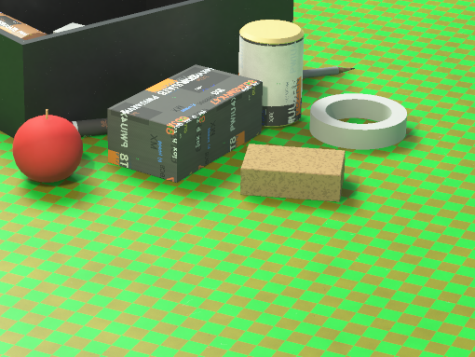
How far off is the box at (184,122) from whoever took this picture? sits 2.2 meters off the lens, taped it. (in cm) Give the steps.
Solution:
Distance ≈ 220.0 cm (as stated)
There's nothing to calculate: the depth is 220.0 cm.
